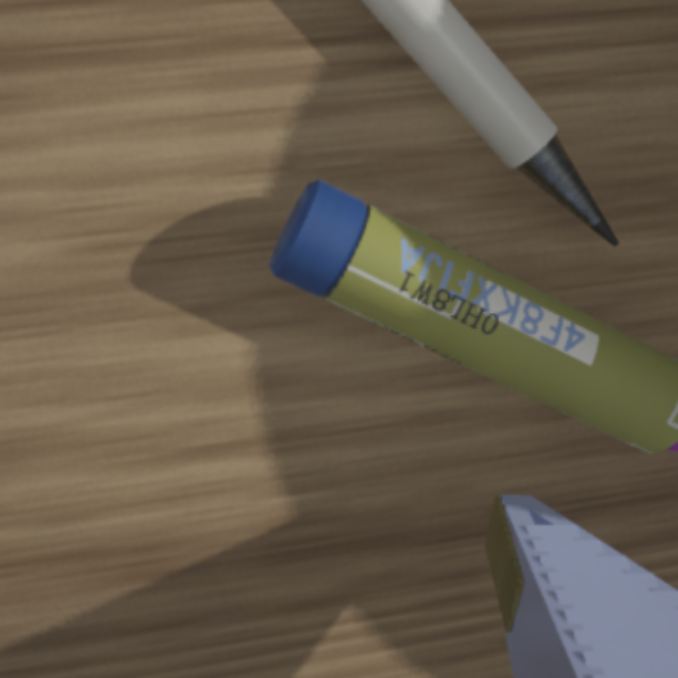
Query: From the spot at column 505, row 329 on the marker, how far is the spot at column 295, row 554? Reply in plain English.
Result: Straight-line distance, the spot at column 505, row 329 on the marker to the spot at column 295, row 554: 5.1 cm.
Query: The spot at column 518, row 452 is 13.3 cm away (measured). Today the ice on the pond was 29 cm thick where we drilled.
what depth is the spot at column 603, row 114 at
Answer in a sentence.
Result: Seen from the camera, the spot at column 603, row 114 lies at a depth of 12.8 cm.
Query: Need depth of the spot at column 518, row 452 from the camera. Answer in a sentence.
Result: The spot at column 518, row 452 has a depth from the camera of 13.3 cm.
